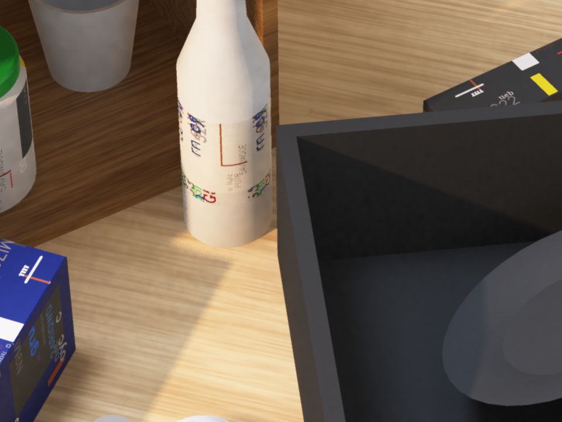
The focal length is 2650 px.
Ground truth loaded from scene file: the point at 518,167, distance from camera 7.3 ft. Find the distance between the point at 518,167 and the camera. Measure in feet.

7.3 ft

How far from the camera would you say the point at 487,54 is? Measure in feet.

8.1 ft

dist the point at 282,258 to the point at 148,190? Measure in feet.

0.5 ft

